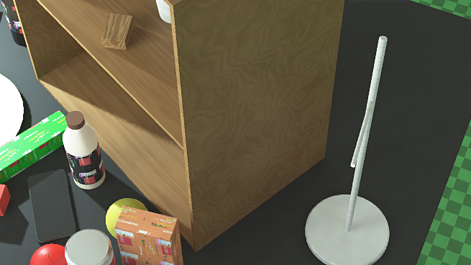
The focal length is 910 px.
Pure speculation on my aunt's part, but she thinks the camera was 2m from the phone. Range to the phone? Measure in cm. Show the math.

Real span: about 6.8 cm
Edges: (31, 210), (70, 202)
Span in pixels = sqrt((70 - 31)^2 + (210 - 202)^2) = 40 px
Distance from the camera = focal length * real span / span in pixels = 910 * 6.8 / 40 = 154.7 cm
